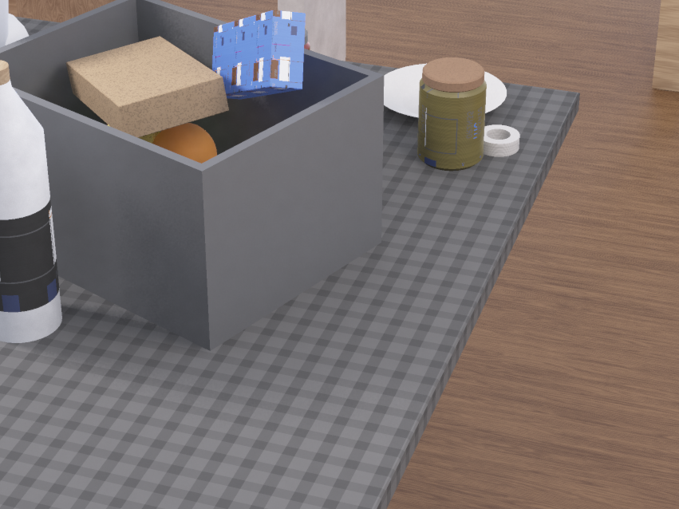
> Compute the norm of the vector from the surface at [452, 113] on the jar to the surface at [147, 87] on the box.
1.4ft.
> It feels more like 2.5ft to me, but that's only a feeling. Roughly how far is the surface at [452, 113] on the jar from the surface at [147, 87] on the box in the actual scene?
1.4ft.
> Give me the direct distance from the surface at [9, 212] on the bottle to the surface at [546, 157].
2.5ft.
